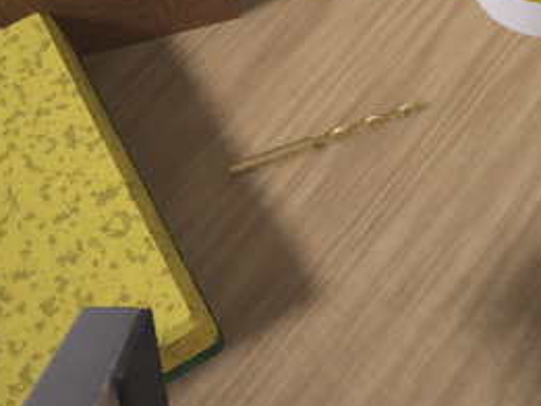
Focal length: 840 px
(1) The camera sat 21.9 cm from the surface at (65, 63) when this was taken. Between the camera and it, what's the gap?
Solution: 21.9 cm
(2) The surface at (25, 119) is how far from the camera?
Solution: 21.4 cm
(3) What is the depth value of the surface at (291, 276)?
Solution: 21 cm
